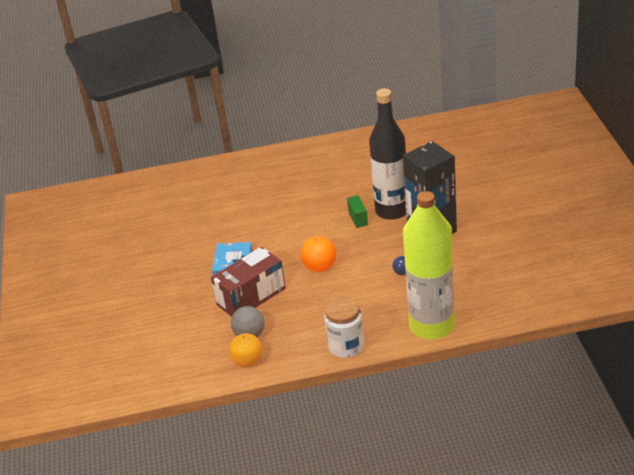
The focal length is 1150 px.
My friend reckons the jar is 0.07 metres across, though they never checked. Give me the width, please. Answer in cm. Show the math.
Depth: about 215.6 cm
Opposite edges: (325, 329), (362, 325)
Span in the image = sqrt((362 - 325)^2 + (329 - 325)^2) = 37 px
Real span = depth * span in the image / focal length = 215.6 * 37 / 1150 = 6.9 cm
